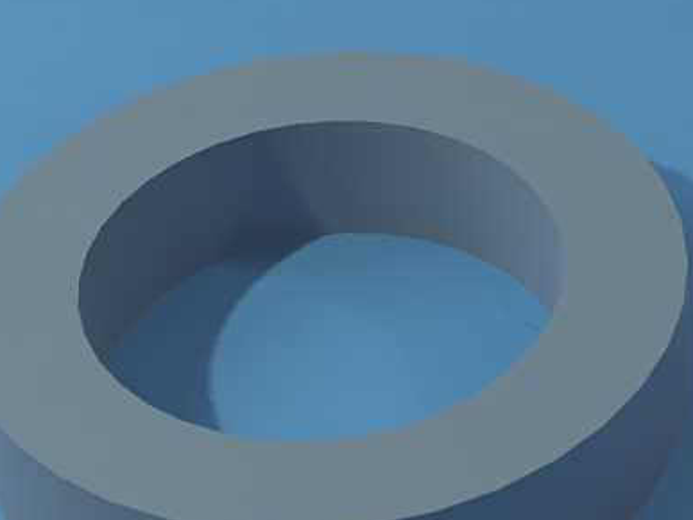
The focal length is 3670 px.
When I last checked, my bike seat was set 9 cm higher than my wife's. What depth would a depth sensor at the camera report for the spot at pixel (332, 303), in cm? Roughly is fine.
Approximately 60 cm
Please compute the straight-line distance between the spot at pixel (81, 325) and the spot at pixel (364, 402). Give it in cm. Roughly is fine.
Approximately 5 cm
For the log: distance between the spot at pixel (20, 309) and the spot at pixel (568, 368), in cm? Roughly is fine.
Approximately 9 cm
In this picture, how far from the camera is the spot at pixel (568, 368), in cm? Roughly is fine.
Approximately 55 cm
